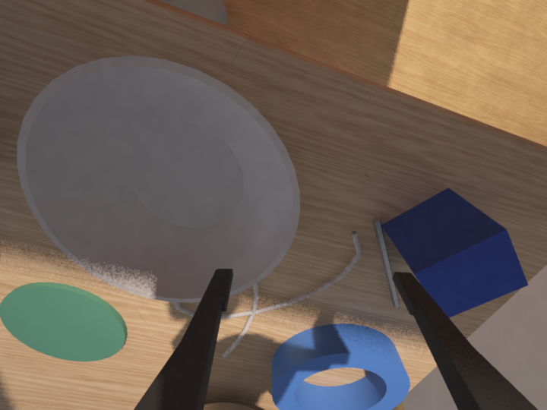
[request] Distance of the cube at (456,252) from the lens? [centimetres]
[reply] 12 centimetres
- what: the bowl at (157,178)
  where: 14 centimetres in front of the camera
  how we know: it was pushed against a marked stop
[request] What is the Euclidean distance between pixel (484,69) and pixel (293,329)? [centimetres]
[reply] 84.8 centimetres
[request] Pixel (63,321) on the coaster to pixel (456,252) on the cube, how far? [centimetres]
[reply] 26.3 centimetres
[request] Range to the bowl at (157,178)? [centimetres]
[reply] 14 centimetres
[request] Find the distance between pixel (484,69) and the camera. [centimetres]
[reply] 68.2 centimetres
